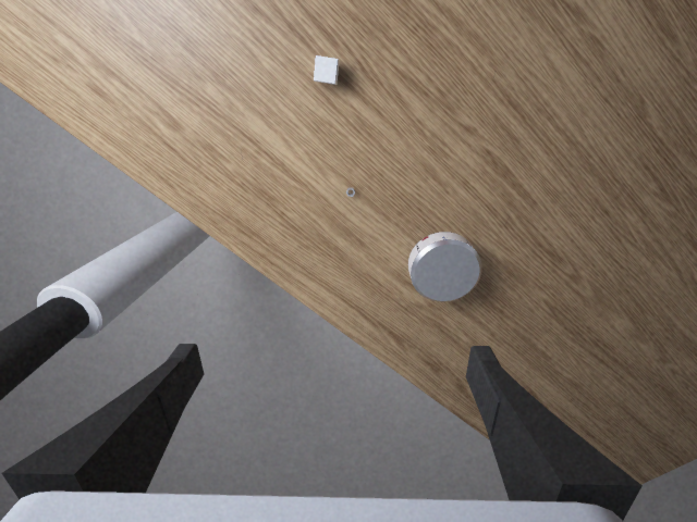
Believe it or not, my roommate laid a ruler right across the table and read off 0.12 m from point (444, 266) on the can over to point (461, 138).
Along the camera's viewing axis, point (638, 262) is 0.352 m out.
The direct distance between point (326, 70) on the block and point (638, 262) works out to 0.364 m.
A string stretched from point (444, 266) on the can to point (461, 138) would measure 0.12 m.
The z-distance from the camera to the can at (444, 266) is 0.331 m.
